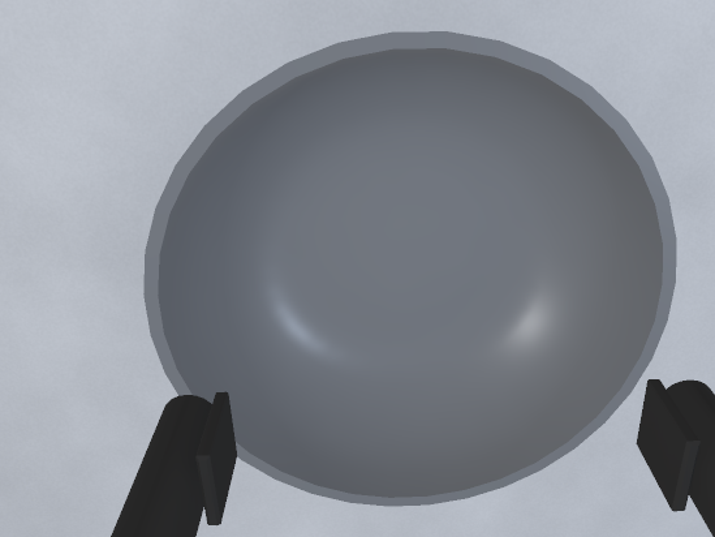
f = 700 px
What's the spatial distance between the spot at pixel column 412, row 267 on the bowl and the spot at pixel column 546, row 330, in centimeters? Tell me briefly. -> Around 3.9 cm, point to point.
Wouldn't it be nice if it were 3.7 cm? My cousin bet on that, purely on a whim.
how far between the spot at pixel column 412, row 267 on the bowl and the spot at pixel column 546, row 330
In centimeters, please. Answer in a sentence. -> They're about 3.9 cm apart.
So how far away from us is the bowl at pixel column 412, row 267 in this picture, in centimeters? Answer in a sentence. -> It's roughly 18.3 cm from the lens.
